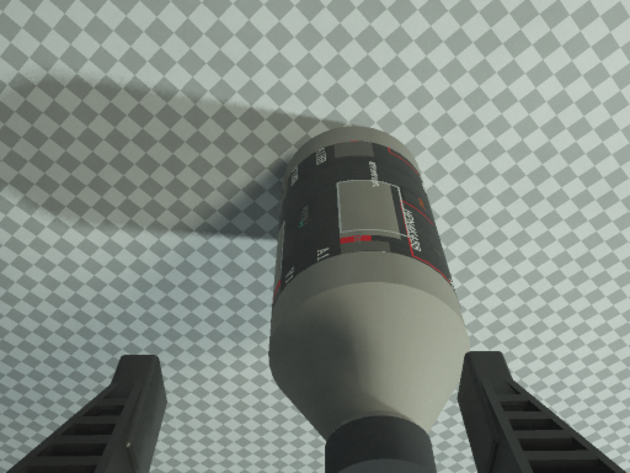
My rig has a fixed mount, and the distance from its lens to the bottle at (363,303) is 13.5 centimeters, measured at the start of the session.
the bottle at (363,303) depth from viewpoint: 13.5 centimeters
